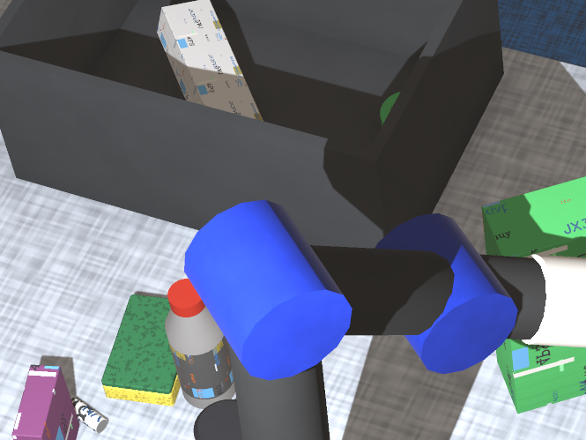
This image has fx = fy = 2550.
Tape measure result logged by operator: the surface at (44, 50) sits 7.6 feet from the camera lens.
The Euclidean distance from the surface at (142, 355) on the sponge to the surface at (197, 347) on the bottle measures 0.3 feet.
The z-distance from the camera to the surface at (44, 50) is 7.6 feet.
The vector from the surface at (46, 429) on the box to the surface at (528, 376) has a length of 1.3 feet.
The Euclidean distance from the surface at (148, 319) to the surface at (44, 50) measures 0.9 feet.
